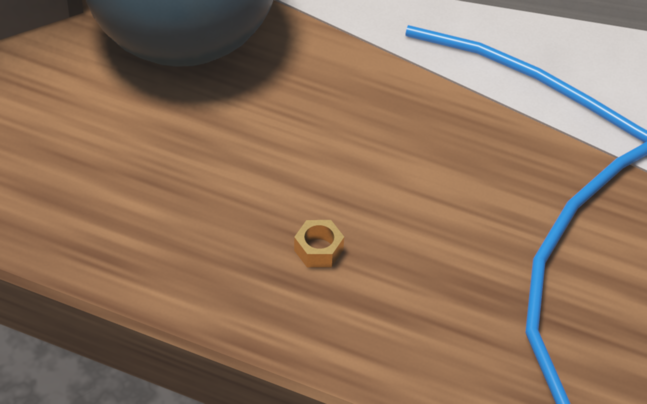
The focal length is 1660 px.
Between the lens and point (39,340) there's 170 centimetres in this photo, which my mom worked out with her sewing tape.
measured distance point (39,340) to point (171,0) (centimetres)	111.1
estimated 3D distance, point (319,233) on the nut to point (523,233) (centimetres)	7.9
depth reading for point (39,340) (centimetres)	170
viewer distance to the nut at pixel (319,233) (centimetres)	63.4
